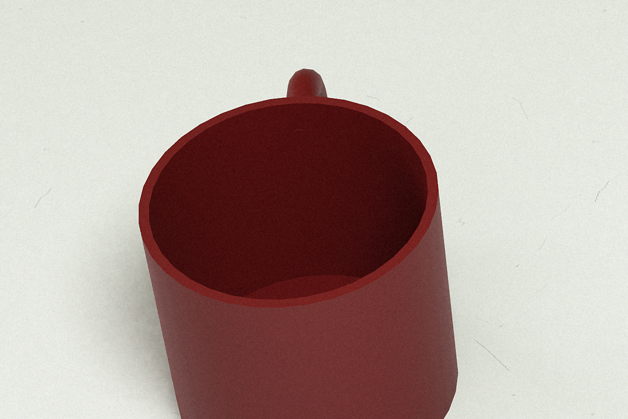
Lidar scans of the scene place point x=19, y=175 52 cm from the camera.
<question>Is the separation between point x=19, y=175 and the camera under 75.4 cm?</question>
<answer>Yes.</answer>
